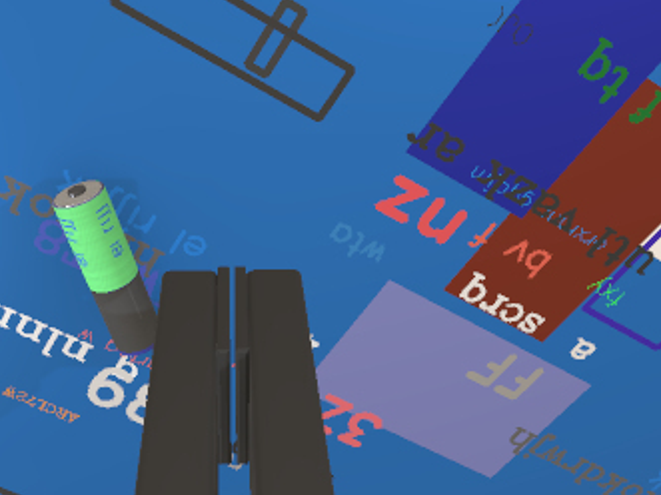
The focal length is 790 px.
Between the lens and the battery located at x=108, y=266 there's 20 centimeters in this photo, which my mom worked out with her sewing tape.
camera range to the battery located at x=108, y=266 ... 20 centimeters.
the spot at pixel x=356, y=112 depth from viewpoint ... 20 centimeters.
